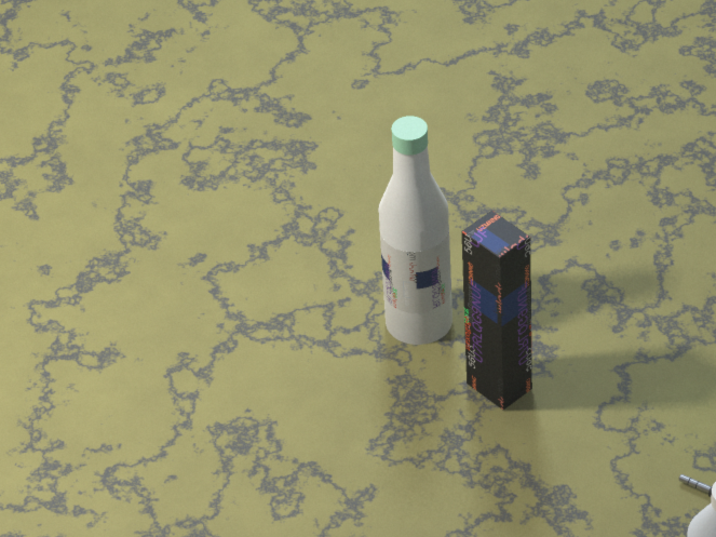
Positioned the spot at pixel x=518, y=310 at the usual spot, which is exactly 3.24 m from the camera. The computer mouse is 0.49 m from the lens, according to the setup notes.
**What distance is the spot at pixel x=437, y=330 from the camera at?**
around 3.4 m

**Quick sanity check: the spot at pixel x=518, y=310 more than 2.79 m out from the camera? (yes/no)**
yes

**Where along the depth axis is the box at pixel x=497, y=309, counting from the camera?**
around 3.22 m

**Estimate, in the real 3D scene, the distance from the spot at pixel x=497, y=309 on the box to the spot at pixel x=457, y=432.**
around 0.17 m

